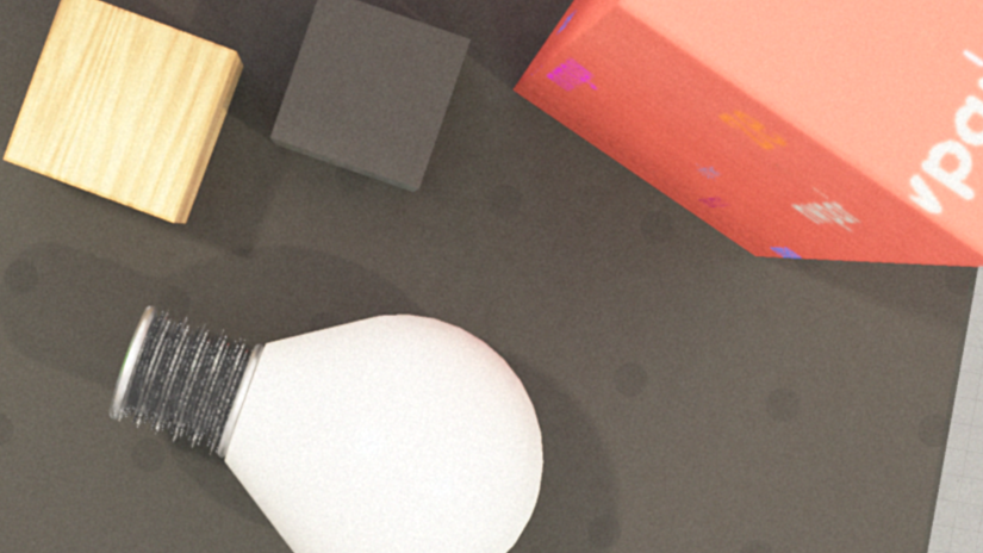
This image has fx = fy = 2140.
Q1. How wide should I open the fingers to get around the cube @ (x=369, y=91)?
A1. Approximately 3.2 centimetres.

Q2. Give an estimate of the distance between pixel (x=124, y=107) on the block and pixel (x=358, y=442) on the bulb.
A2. Approximately 8.4 centimetres.

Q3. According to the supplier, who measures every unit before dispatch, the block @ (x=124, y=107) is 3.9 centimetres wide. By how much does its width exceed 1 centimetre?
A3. 2.9 centimetres.

